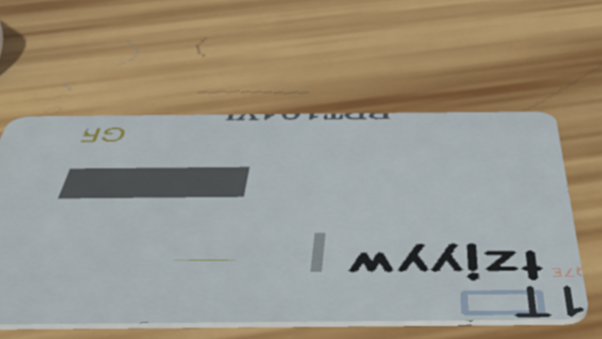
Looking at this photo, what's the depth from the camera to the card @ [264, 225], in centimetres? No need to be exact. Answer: The depth at the card @ [264, 225] is 20 cm.
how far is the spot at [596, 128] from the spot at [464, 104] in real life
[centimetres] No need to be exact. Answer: Measured point to point, the spot at [464, 104] and the spot at [596, 128] are 2 cm apart.
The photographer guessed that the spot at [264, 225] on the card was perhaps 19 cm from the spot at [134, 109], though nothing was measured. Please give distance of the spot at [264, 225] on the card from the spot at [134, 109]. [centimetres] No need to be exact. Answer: Straight-line distance, the spot at [264, 225] on the card to the spot at [134, 109]: 4 cm.
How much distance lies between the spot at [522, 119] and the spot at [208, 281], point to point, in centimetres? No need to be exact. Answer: The segment joining the spot at [522, 119] and the spot at [208, 281] has a length of 6 cm.
